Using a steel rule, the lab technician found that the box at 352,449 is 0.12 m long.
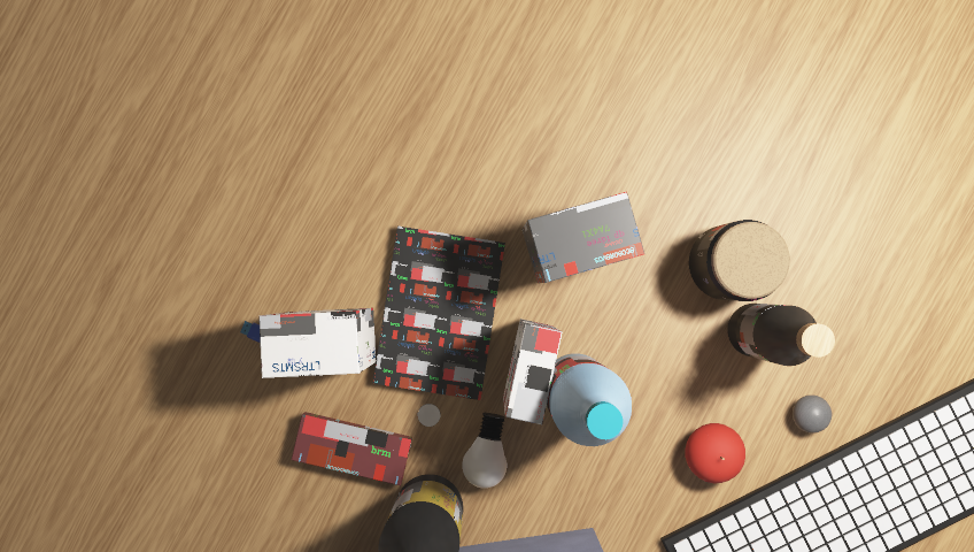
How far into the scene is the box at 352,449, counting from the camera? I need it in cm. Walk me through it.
Actual span ≈ 12.0 cm, as given
Endpoints: (298, 435), (406, 461)
Span in the image = √((406 - 298)² + (461 - 435)²) = 111 px
Focal length ≈ 1070 px
Depth = focal length · actual span / span in the image = 1070 · 12.0 / 111 = 115.7 cm
